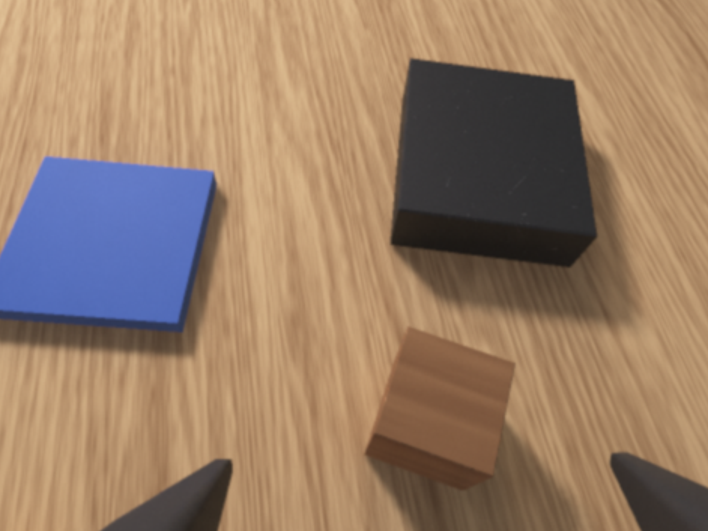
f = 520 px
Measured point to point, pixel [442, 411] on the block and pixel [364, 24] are 223 millimetres apart.
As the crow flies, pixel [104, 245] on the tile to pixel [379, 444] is 127 millimetres.
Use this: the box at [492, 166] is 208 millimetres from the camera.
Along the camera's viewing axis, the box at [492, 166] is 208 millimetres out.
